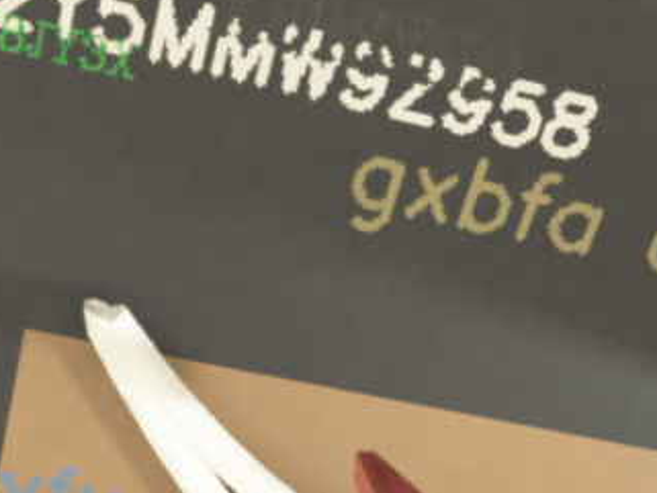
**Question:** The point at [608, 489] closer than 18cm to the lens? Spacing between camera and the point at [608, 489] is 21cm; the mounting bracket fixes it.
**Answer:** nope

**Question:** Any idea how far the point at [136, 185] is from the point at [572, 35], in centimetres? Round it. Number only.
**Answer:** 10

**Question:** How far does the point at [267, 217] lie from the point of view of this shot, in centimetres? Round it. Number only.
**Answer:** 16

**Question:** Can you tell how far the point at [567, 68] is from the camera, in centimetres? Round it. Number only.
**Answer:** 17

